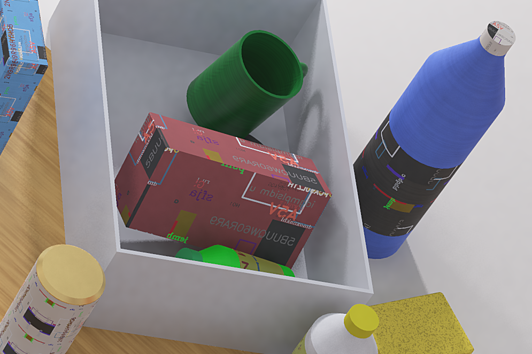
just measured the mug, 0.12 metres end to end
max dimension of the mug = 0.12 metres
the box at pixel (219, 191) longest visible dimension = 0.2 metres
